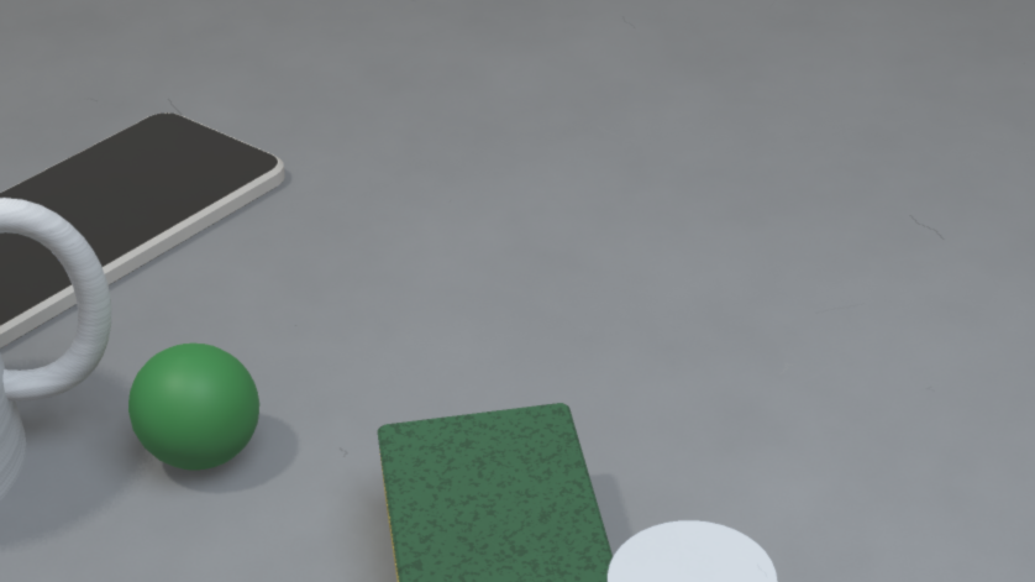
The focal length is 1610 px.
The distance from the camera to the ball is 49cm.
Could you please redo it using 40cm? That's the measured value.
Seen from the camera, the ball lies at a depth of 40cm.
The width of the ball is 3cm.
